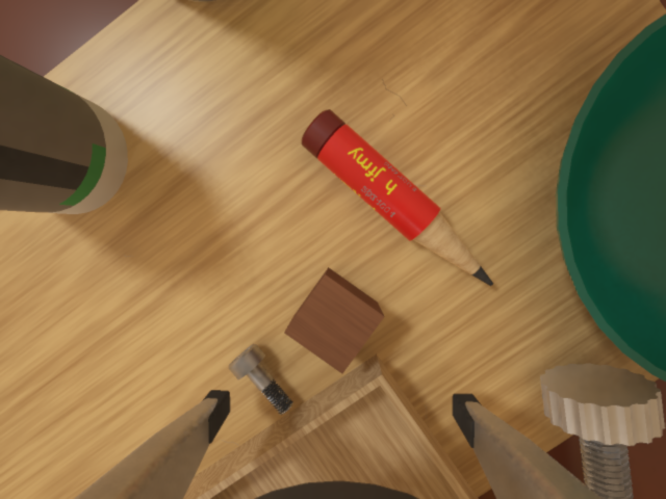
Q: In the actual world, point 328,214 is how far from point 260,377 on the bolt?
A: 7.7cm
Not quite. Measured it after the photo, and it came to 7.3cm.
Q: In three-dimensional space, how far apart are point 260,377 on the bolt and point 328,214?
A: 7.3cm
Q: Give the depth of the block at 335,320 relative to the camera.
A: 12.9cm
